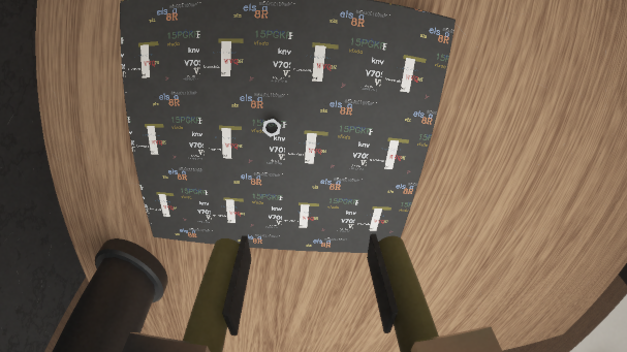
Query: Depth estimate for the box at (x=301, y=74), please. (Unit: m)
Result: Roughly 0.151 m.
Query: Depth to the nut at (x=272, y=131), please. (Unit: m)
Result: Close to 0.164 m.
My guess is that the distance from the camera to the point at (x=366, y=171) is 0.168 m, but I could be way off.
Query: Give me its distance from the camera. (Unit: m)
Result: It's roughly 0.182 m from the lens.
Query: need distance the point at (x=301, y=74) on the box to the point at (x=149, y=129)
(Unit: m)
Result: Approximately 0.1 m.
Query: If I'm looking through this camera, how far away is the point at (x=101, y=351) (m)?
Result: Approximately 0.162 m.
